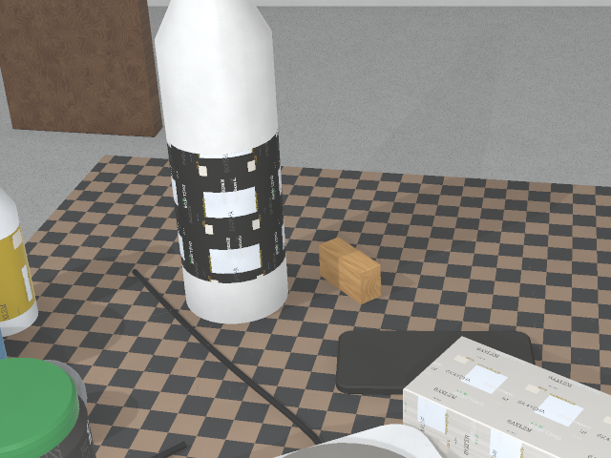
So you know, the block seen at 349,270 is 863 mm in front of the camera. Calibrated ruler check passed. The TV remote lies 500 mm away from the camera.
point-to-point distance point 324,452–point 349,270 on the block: 293 mm
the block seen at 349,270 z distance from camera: 863 mm
